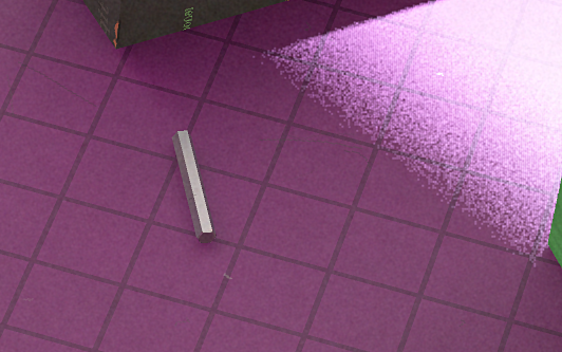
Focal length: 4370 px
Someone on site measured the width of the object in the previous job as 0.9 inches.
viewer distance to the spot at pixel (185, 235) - 42.1 inches
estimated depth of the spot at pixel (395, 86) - 43.8 inches
